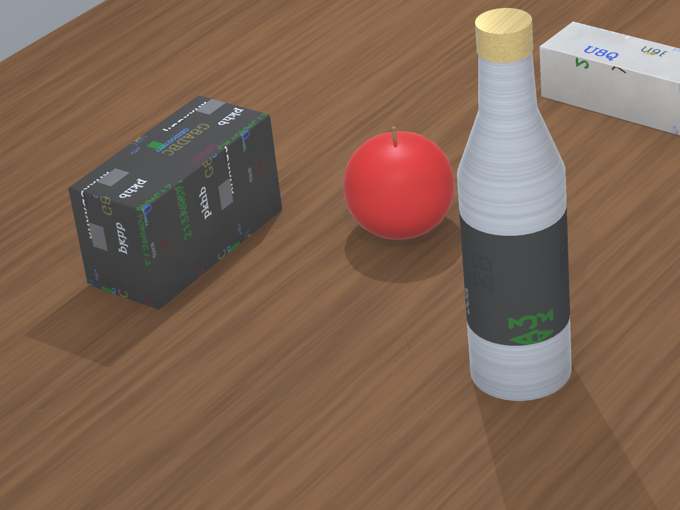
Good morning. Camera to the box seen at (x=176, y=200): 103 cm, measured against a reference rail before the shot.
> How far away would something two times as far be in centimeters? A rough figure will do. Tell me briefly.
That would be 206 cm.
